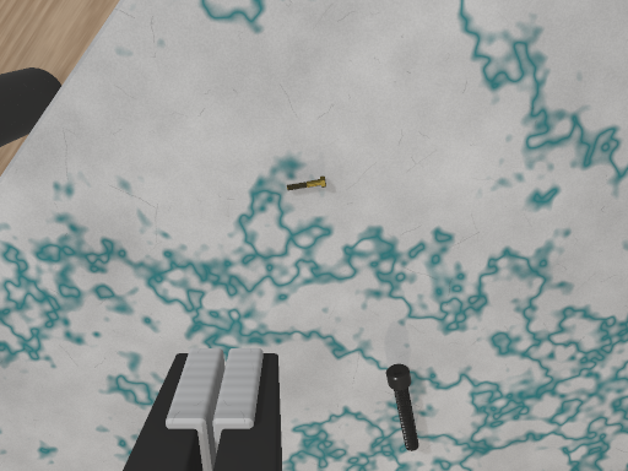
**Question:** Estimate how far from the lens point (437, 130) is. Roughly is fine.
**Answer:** around 22cm

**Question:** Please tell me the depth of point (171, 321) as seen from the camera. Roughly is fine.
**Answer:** around 26cm

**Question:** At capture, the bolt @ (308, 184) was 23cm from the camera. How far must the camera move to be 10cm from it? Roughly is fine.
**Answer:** 13cm

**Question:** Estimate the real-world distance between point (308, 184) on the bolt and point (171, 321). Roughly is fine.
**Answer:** around 10cm

